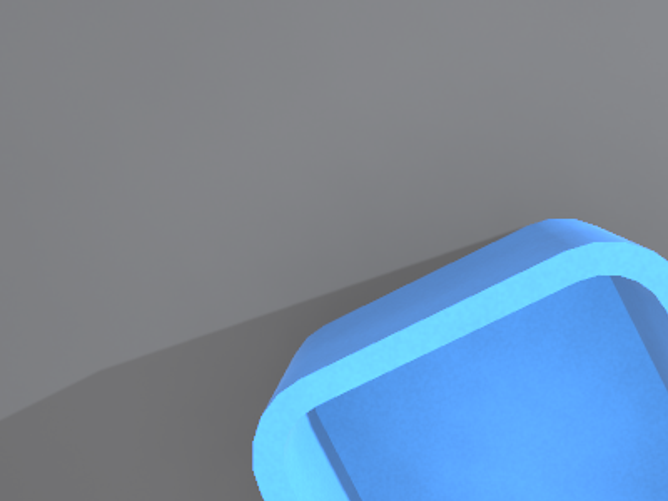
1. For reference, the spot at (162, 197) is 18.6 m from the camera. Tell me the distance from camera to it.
18.6 m can't be right. It looks like about 18.6 cm.
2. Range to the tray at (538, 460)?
It's 18.3 cm away.
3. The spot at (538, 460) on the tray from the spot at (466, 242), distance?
roughly 4.5 cm
